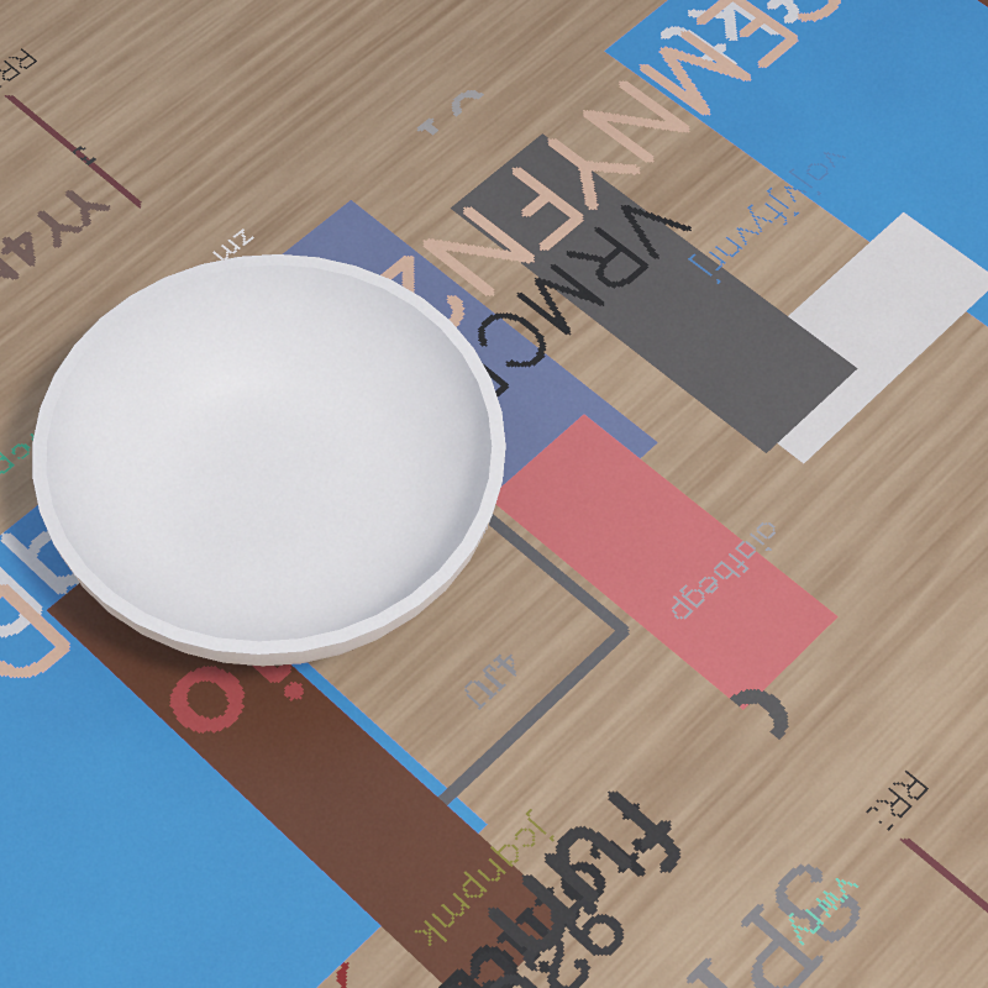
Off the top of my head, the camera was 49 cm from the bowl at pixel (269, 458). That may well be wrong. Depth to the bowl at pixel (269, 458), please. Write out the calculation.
Physical span ≈ 10.2 cm
Endpoints: (33, 440), (501, 479)
Apparent span = √((501 − 33)² + (479 − 440)²) = 470 px
Focal length ≈ 2390 px
Depth = focal length × physical span ÷ apparent span = 2390 × 10.2 ÷ 470 = 51.9 cm
